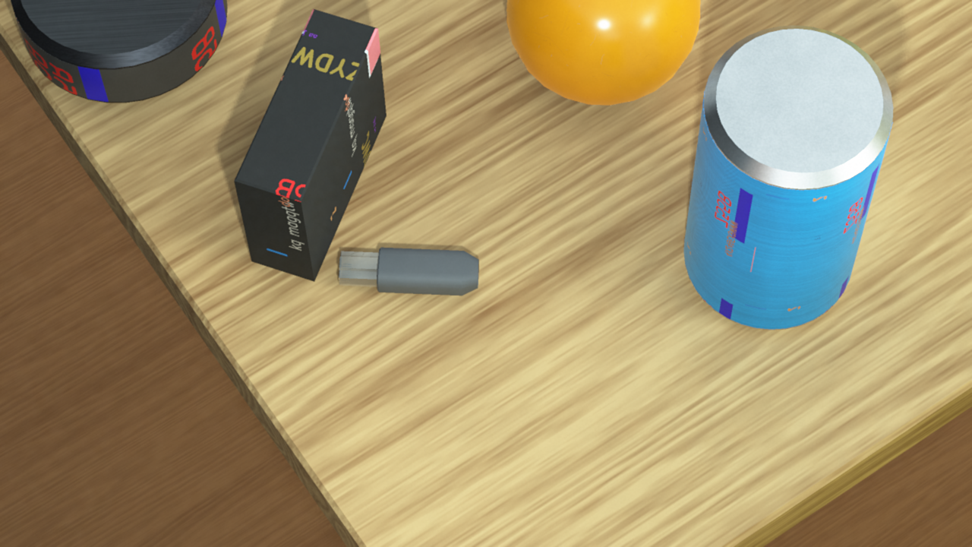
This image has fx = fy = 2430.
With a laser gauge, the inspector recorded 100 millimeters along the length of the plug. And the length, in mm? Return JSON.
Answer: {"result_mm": 100}
